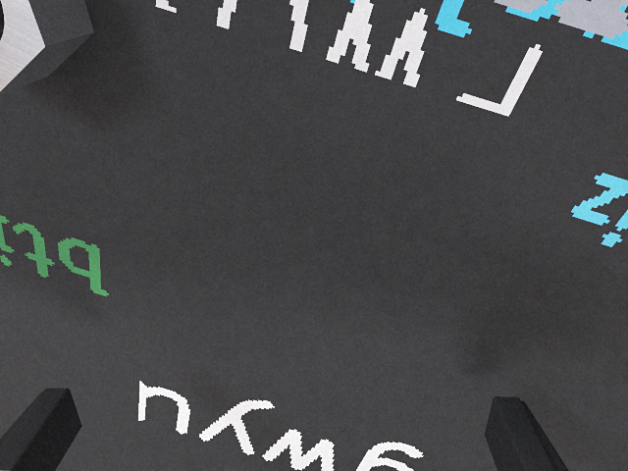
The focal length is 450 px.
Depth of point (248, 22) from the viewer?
0.076 m
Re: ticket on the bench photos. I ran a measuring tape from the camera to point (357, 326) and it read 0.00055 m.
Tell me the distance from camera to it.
I think there's been a mix-up: it looks like 0.109 m, not 0.00055 m.
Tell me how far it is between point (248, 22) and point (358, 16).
0.019 m
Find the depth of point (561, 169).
0.08 m
